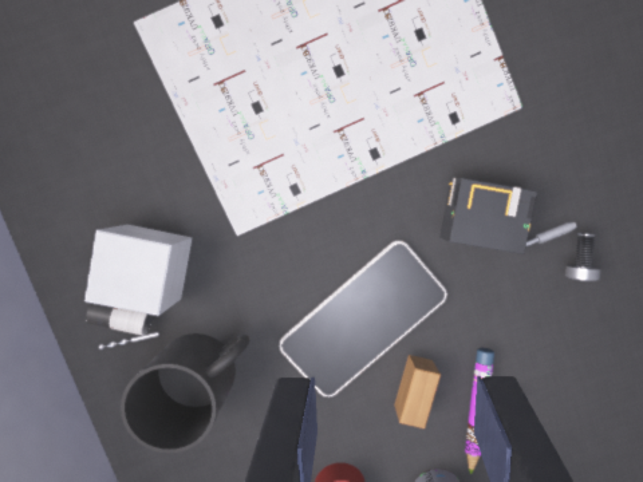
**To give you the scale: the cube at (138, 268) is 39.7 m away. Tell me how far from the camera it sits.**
That 39.7 m doesn't fit this picture. I'd estimate 39.7 centimeters.

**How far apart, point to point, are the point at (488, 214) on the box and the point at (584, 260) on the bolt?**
11.2 centimeters.

